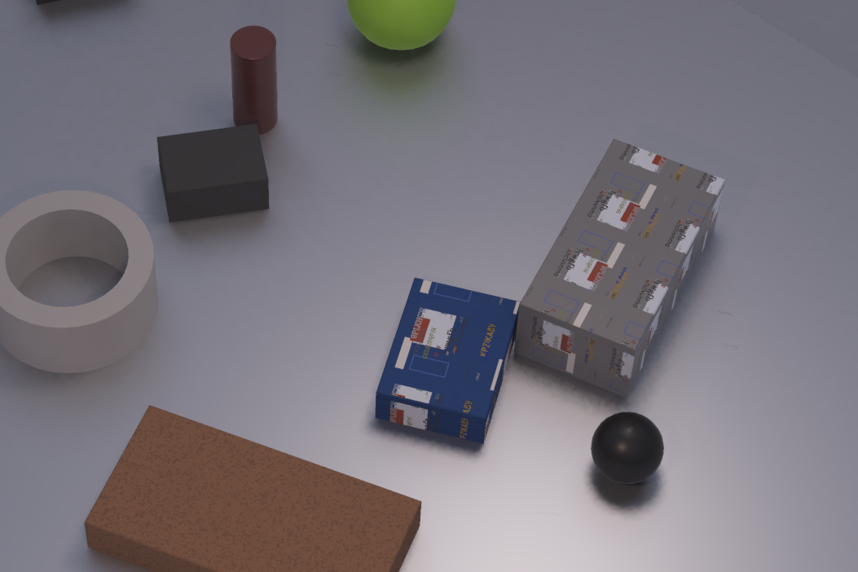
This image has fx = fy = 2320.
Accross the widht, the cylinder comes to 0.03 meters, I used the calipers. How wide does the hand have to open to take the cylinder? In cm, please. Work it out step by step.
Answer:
True span ≈ 3.0 cm (from the question)
There's nothing to calculate: the width is 3.0 cm.
